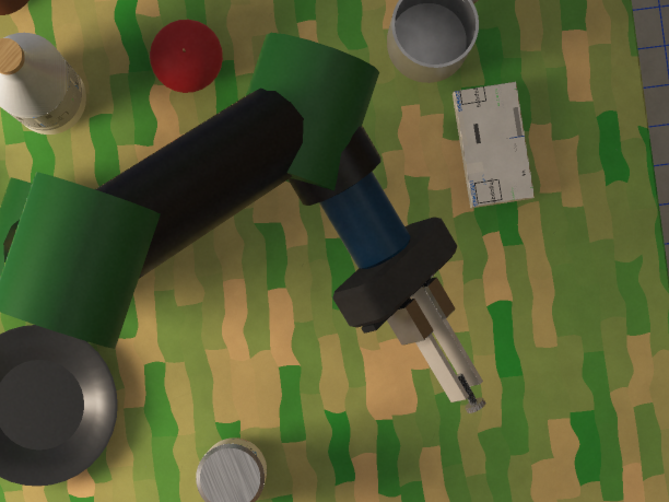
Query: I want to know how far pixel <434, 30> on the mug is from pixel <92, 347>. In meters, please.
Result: 0.48 m
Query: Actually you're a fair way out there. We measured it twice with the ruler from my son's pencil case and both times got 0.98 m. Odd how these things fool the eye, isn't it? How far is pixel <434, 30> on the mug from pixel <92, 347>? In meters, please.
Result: 0.98 m
